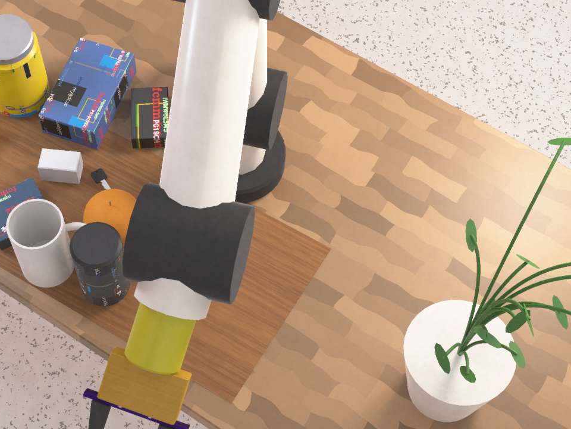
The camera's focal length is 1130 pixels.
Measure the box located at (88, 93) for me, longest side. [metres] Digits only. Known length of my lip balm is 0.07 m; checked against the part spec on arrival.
0.15
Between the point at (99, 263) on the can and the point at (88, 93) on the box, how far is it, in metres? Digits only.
0.32
